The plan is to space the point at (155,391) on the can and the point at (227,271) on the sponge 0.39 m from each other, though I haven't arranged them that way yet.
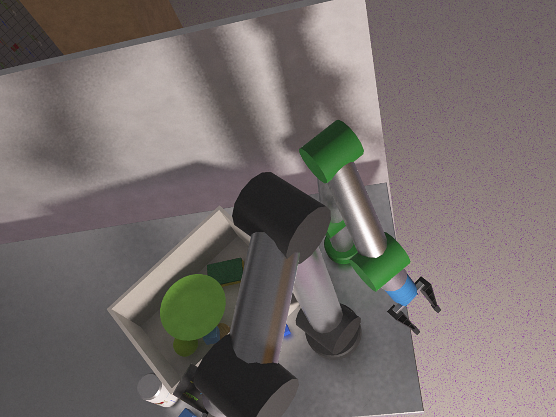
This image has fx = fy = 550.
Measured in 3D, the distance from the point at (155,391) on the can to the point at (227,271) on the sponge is 0.38 m.
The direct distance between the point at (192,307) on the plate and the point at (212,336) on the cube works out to 0.11 m.
